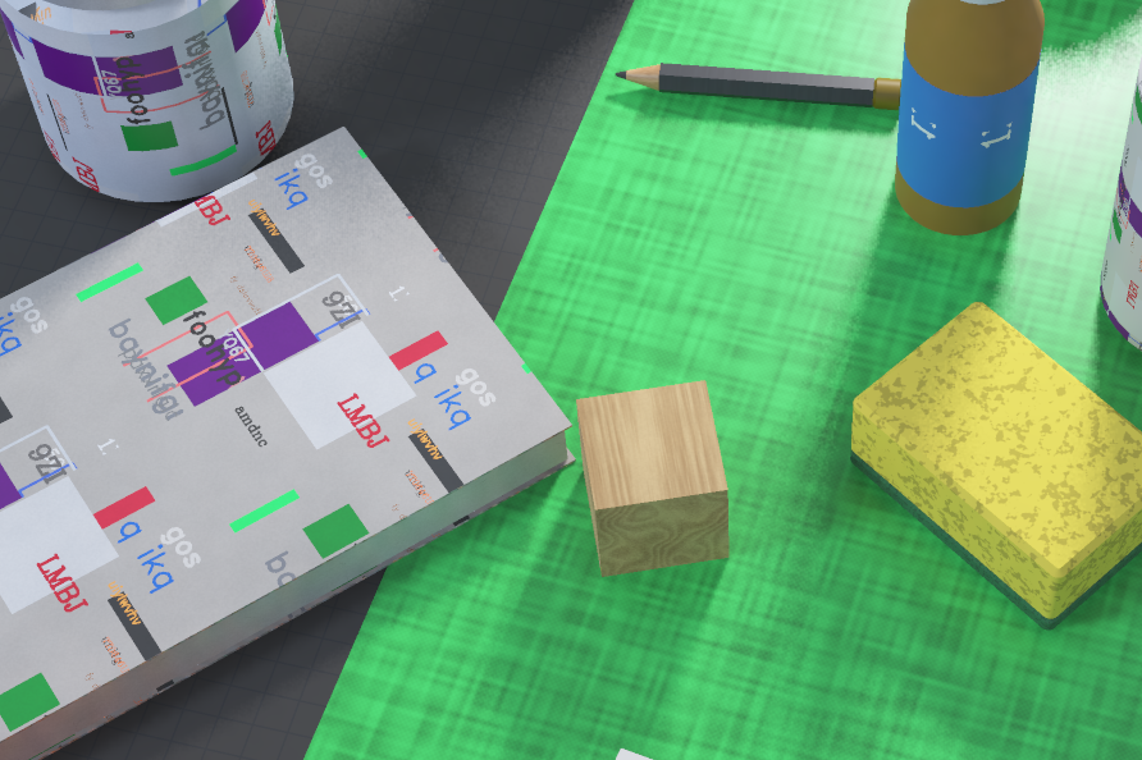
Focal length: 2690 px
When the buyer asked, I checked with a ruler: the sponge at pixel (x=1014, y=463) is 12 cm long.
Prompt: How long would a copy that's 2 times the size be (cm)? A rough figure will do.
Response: That would be 24 cm.

